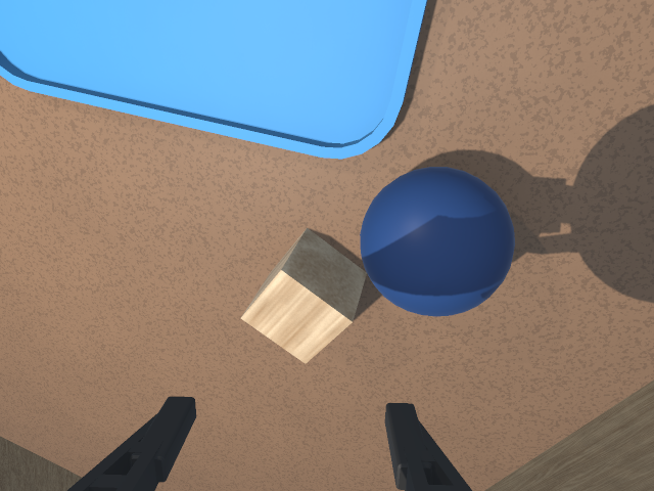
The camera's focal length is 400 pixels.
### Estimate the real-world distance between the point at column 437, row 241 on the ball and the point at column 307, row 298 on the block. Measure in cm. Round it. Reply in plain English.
The distance from the point at column 437, row 241 on the ball to the point at column 307, row 298 on the block is 8cm.

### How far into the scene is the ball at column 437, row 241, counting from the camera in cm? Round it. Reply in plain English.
The distance from the camera to the ball at column 437, row 241 is 15cm.

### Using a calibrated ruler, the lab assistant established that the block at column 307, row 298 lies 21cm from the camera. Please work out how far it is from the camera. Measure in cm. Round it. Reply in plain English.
The distance between the lens and the block at column 307, row 298 is 21cm.

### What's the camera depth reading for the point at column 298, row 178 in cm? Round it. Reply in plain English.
The point at column 298, row 178 has a depth from the camera of 23cm.

